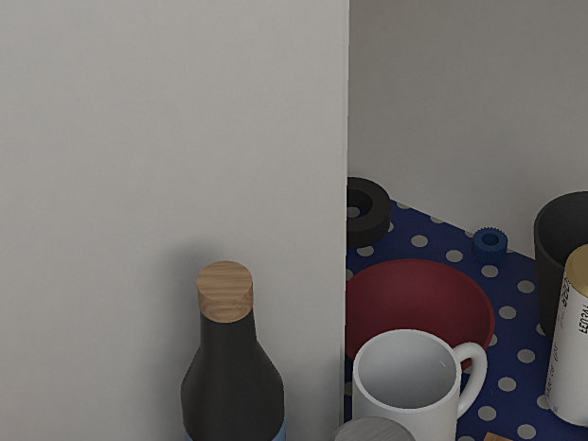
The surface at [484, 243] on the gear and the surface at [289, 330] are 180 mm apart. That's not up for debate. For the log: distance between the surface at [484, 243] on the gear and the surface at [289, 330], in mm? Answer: 180 mm.
